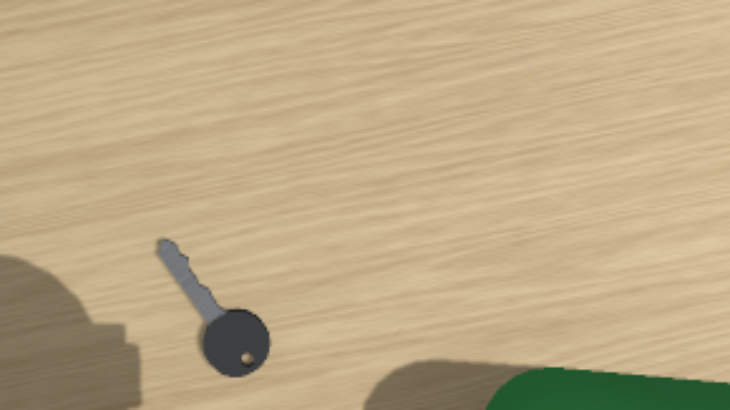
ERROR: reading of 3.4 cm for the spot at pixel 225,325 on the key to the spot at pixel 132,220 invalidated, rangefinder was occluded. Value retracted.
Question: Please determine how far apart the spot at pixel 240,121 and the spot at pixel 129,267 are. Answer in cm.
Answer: 5.4

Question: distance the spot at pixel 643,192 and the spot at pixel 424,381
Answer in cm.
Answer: 8.5

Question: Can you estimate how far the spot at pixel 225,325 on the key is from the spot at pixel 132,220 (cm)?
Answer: 4.1

